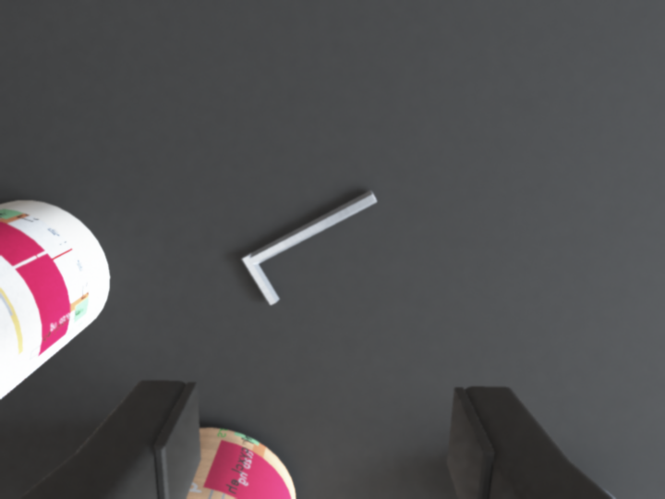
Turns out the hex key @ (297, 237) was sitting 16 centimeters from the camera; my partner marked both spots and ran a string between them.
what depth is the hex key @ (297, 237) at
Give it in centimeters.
16 centimeters

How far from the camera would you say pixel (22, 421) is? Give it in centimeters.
18.7 centimeters

